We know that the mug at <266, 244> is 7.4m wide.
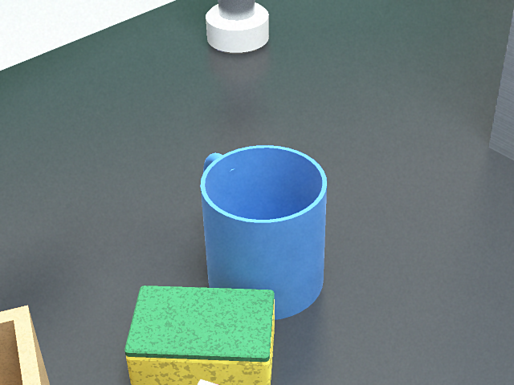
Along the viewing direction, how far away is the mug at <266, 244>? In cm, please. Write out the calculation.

7.4m can't be right, so I'll go by the picture.
Real size ~ 8.5 cm
Edge pixels: (204, 232), (324, 232)
Apparent size = 324 - 204 = 120 px
Focal length ~ 840 px
Distance = focal length * real size / apparent size = 840 * 8.5 / 120 = 59.5 cm
